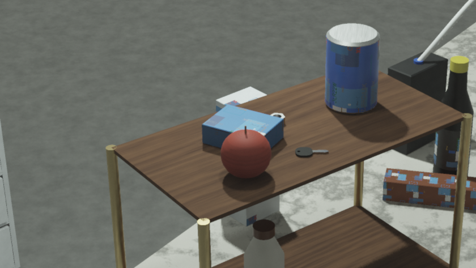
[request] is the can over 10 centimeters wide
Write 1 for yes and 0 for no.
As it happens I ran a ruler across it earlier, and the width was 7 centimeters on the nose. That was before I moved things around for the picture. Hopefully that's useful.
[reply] 0
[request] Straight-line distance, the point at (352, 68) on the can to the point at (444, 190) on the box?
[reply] 38 centimeters
